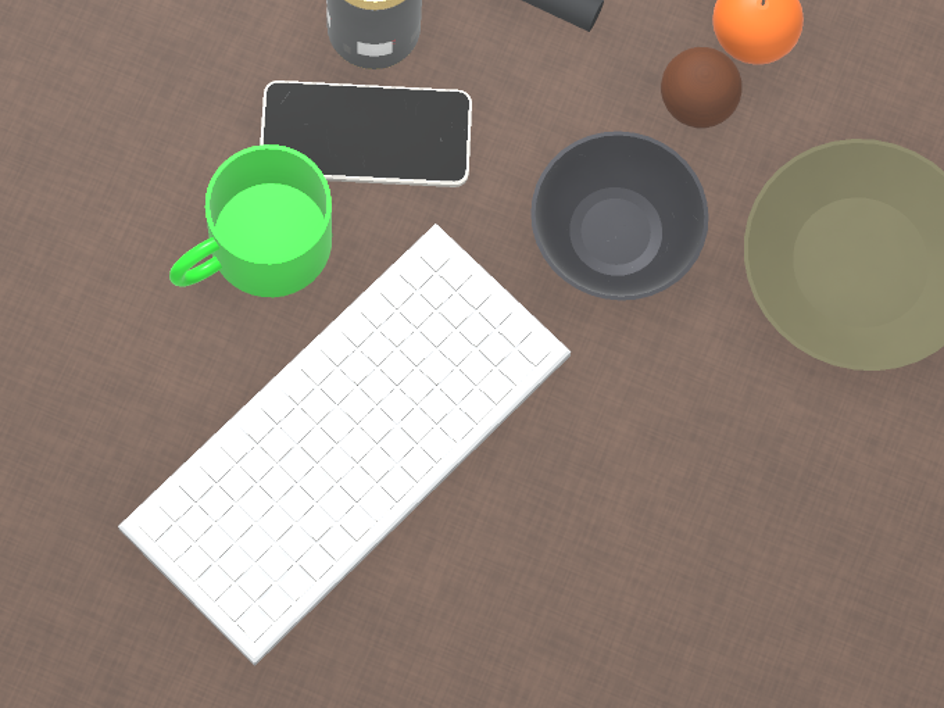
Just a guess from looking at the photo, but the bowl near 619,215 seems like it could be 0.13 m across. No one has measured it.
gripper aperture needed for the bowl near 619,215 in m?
0.12 m wide.
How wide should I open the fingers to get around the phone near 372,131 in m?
Around 0.07 m, I'd say.
